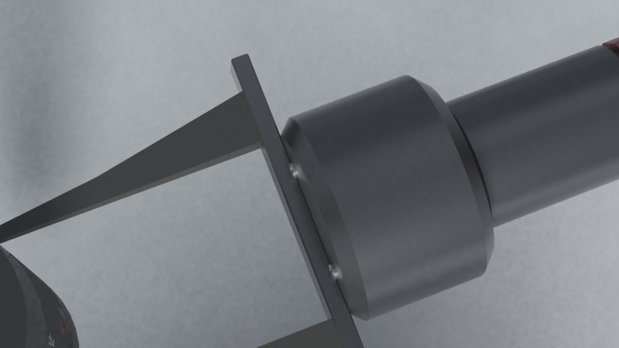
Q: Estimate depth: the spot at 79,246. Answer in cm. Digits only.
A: 62.2
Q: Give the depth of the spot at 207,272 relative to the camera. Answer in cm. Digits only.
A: 62.1
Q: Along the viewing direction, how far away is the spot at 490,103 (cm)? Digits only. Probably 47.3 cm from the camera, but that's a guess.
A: 44.6
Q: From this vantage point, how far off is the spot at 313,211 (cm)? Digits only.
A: 43.9
